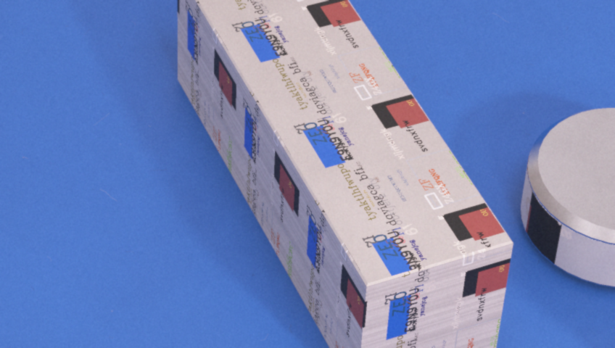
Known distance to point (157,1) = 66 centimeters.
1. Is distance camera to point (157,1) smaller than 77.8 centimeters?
yes
